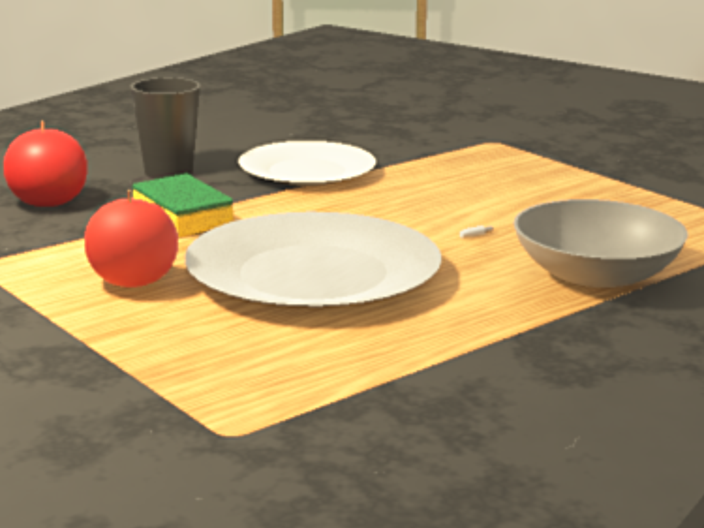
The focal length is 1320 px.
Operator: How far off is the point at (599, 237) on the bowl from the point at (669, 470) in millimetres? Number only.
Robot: 395
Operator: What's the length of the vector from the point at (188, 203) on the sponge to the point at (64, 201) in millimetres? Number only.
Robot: 145
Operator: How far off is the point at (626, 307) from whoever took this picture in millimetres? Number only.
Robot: 1098
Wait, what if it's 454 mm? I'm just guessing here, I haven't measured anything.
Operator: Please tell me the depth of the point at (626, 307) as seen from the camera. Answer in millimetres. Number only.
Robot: 1098
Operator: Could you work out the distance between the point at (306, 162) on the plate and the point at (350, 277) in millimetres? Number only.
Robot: 337
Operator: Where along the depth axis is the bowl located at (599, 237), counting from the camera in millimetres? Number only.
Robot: 1212
